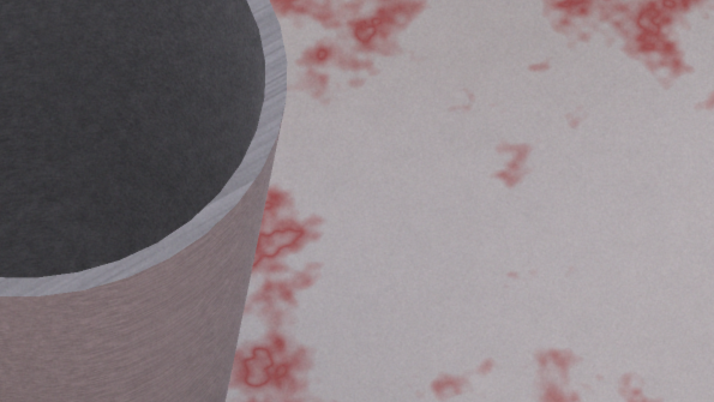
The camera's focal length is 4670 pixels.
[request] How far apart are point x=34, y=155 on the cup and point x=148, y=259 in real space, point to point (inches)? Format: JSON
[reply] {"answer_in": 3.2}
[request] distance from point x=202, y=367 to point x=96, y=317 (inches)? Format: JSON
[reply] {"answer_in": 1.6}
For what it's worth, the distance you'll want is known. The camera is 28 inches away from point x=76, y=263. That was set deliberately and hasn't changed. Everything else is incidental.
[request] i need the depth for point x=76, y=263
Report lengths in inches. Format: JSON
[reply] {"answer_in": 28}
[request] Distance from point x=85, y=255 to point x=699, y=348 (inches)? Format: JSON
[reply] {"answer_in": 3.7}
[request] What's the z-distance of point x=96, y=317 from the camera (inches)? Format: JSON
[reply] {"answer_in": 24.5}
